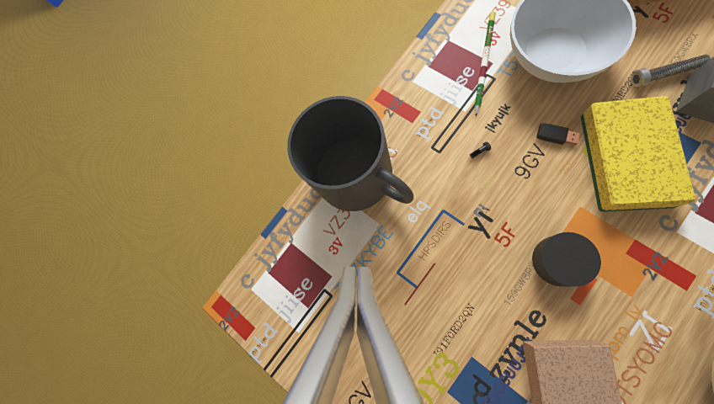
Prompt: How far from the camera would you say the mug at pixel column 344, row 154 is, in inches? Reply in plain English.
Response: Somewhere near 15.9 in.

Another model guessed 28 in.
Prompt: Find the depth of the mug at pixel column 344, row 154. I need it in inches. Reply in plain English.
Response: 15.9 in, roughly.

